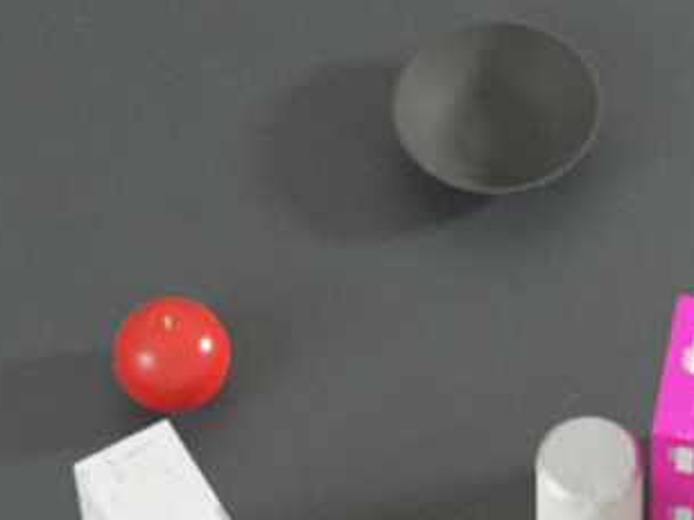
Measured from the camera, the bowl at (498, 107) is 3.7 m away.
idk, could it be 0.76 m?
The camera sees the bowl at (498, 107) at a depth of 3.7 m.
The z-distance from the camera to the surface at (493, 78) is 3.71 m.
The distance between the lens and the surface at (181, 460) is 3.39 m.
